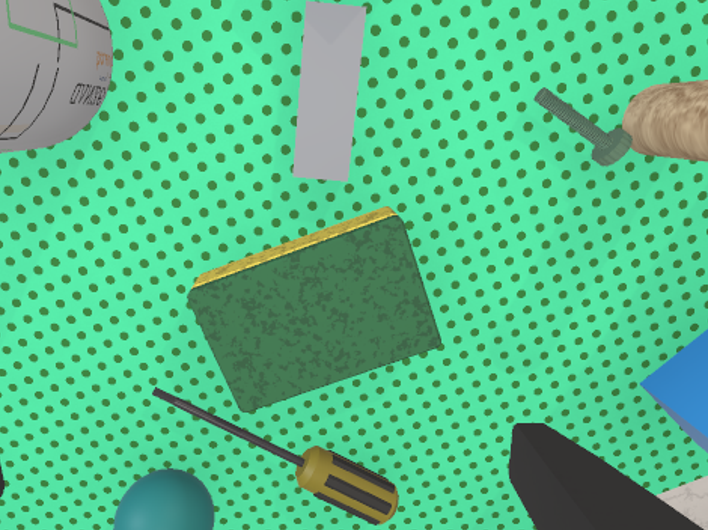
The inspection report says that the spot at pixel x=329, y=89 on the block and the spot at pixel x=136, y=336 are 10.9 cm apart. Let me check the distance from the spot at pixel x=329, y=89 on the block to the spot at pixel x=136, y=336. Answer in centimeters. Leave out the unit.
10.9
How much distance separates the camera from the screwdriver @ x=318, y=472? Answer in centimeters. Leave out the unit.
18.5
